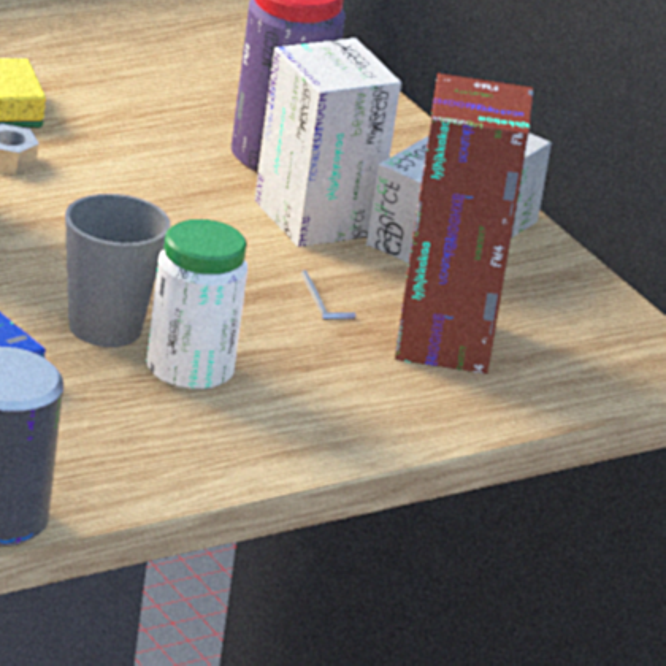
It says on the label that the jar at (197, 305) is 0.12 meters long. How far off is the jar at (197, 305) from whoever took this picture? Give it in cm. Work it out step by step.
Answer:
Physical size ≈ 12.0 cm (from the question)
Opposite edges: (187, 389), (208, 219)
Size in the image = √((208 - 187)² + (389 - 219)²) = 171 px
Focal length ≈ 4100 px
Depth = focal length × physical size / size in the image = 4100 × 12.0 / 171 = 287.7 cm
